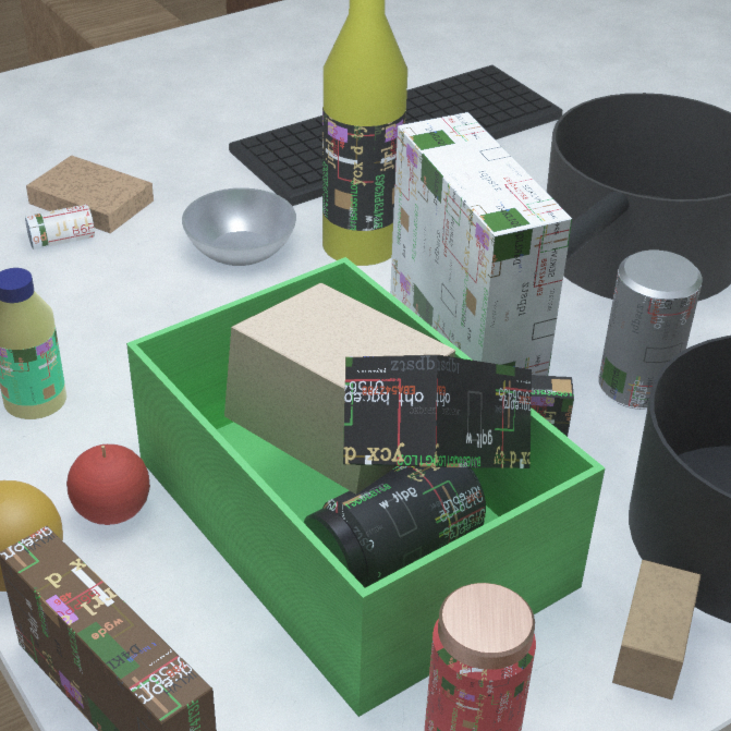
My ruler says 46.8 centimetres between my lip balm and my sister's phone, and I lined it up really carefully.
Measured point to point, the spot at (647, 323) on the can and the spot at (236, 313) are 32.6 centimetres apart.
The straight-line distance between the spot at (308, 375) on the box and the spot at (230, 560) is 15.7 centimetres.
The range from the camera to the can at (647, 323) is 104.4 centimetres.
